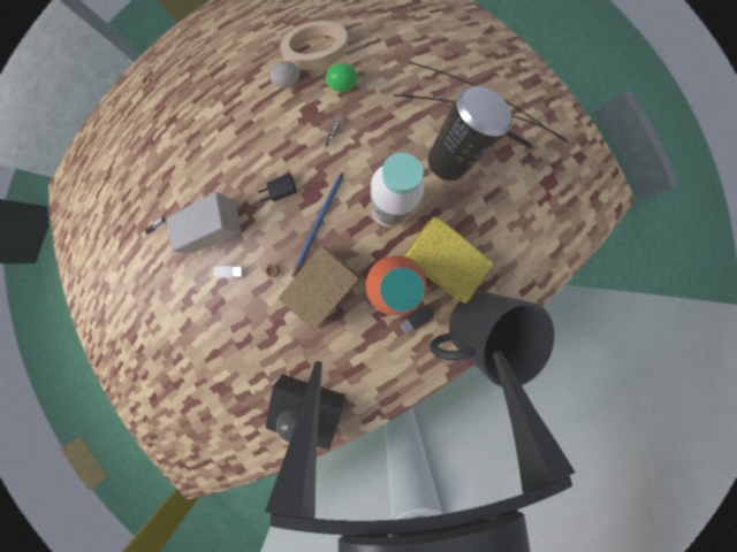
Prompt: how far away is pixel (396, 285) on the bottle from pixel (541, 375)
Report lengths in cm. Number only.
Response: 53.7

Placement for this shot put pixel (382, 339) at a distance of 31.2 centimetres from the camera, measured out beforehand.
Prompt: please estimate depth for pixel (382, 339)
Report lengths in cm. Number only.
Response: 31.2

